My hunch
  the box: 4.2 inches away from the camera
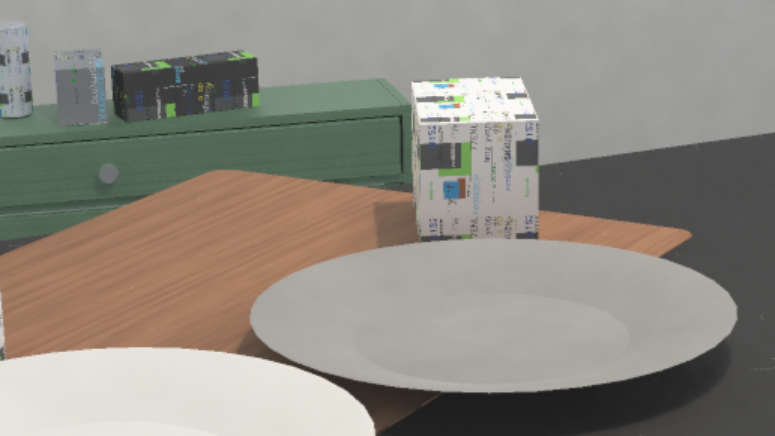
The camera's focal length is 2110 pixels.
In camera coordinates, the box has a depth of 45.9 inches.
